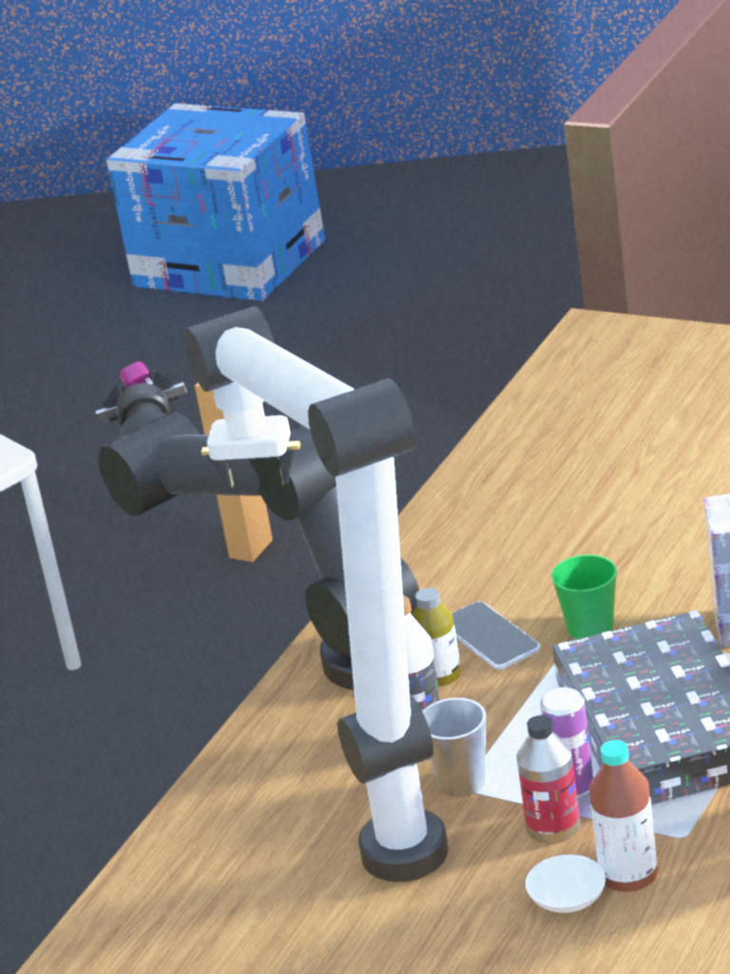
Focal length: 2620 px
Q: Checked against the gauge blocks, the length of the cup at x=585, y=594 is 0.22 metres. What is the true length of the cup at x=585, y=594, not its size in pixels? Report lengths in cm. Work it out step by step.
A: True span = 22.0 cm (given)
No estimate is needed, so the answer is 22.0 cm.
